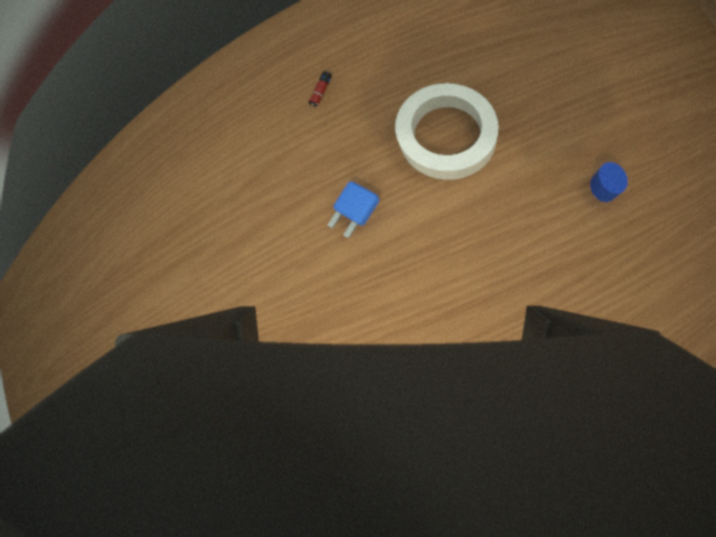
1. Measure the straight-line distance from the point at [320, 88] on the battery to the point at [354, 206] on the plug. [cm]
17.4 cm
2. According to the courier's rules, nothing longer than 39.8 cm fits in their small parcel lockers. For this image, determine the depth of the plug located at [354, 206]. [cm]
36.2 cm
